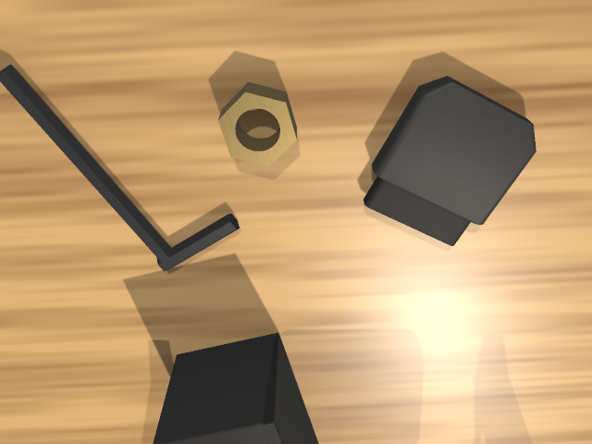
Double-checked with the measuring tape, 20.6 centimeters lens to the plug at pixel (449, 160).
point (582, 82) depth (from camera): 20.4 centimeters
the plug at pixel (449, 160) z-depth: 20.6 centimeters
